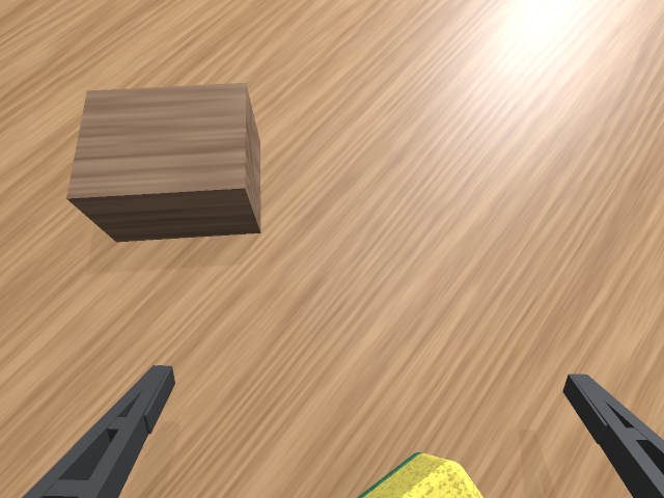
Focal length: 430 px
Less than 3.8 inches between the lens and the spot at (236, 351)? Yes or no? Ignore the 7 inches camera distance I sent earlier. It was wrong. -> no
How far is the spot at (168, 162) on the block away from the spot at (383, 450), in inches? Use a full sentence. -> The distance from the spot at (168, 162) on the block to the spot at (383, 450) is 4.4 inches.
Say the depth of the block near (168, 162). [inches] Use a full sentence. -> The camera sees the block near (168, 162) at a depth of 5.2 inches.
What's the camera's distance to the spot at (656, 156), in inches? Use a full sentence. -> The range from the camera to the spot at (656, 156) is 6.9 inches.
